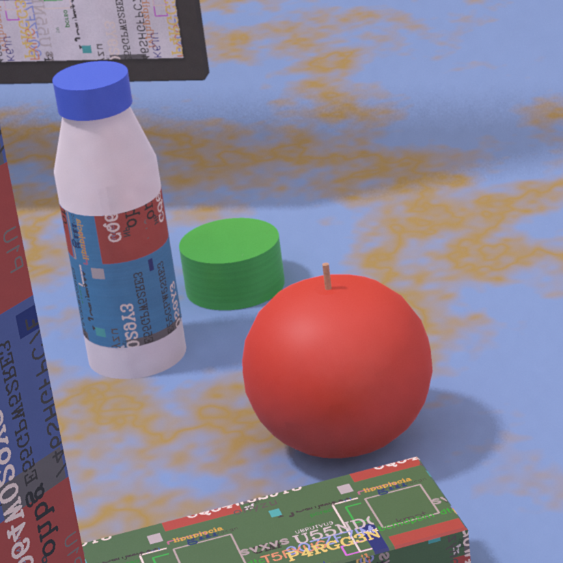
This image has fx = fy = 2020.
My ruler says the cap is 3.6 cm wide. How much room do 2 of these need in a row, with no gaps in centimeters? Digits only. 7.2
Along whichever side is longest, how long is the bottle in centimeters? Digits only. 10.8
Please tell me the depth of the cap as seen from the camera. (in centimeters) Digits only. 71.4
